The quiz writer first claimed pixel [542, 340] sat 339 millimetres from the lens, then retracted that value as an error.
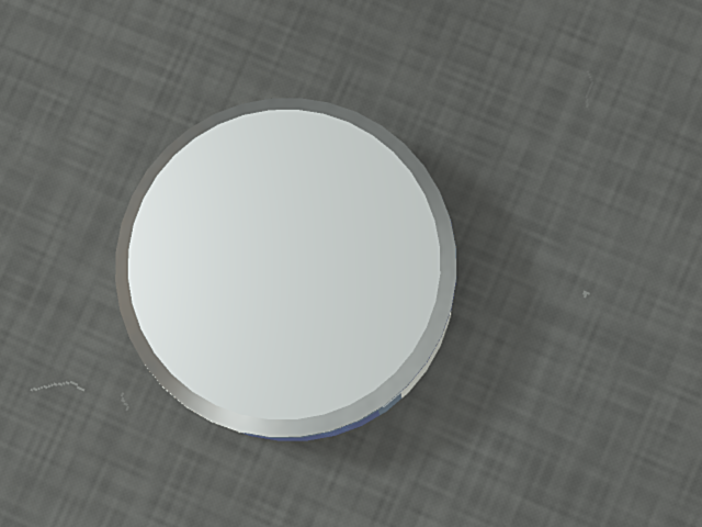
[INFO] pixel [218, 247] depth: 385 millimetres
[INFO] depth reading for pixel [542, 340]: 413 millimetres
